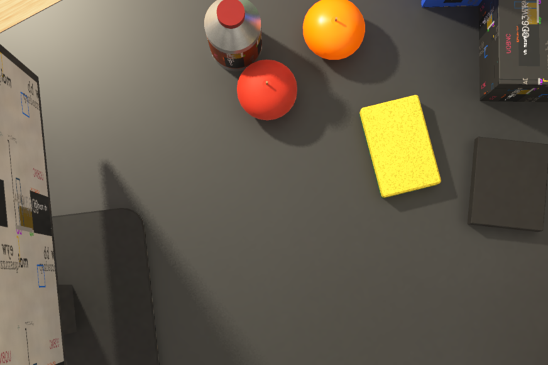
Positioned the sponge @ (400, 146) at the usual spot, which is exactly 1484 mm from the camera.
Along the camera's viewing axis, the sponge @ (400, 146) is 1484 mm out.
